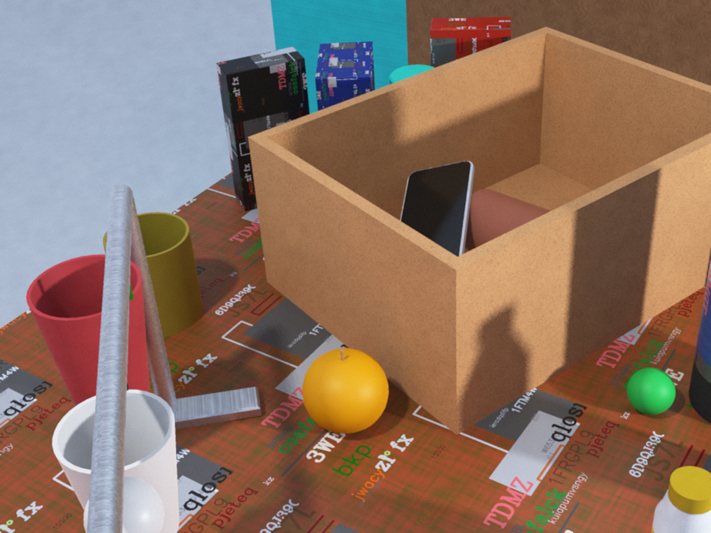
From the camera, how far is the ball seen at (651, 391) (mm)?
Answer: about 842 mm
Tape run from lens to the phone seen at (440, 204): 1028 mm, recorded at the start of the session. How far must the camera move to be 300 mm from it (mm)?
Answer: 728 mm
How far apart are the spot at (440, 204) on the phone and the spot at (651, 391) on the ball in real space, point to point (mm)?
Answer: about 296 mm
